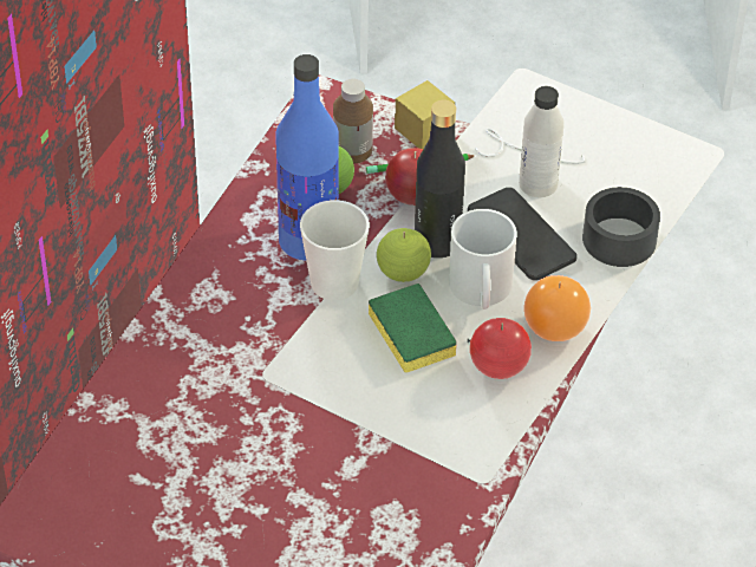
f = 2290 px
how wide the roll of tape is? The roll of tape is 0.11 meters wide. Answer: 0.11 meters wide.
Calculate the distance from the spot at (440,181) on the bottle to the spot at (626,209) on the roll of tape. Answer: It comes to 0.33 meters.
